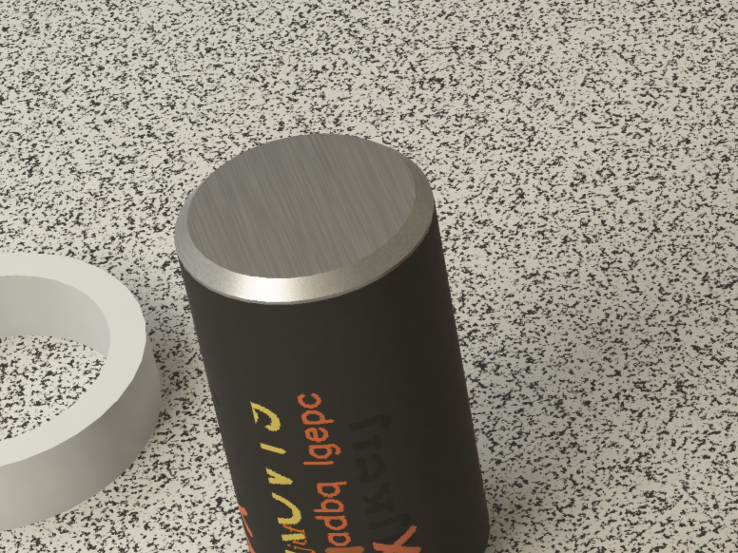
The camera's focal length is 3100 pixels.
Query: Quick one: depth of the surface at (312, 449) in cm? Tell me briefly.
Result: 78.4 centimetres, roughly.
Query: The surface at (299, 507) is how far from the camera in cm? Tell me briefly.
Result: It's roughly 79.9 centimetres from the lens.
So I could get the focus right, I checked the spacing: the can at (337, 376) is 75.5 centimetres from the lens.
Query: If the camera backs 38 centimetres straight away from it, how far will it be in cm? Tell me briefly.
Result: It works out to 113.5 centimetres.
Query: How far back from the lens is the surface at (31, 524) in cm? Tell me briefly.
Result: It's 86.5 centimetres away.
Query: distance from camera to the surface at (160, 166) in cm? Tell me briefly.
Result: It's 98.6 centimetres away.
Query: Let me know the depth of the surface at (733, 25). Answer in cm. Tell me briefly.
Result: The depth is 99.8 centimetres.
